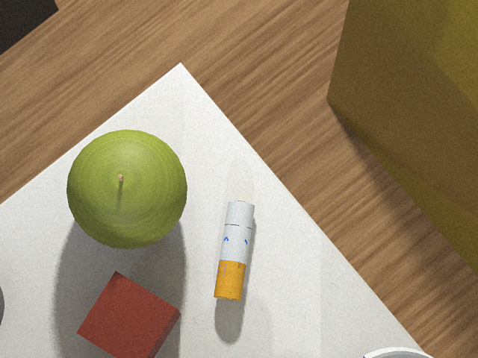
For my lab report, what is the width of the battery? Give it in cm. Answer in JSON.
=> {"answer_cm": 1.7}
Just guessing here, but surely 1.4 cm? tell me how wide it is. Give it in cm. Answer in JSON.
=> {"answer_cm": 1.7}
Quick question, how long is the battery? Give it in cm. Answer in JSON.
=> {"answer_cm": 6.7}
